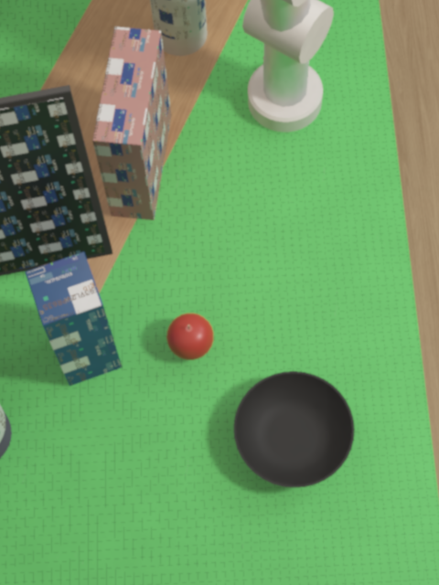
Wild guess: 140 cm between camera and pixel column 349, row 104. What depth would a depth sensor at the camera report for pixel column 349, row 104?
167 cm

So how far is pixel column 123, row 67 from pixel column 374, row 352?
48 cm

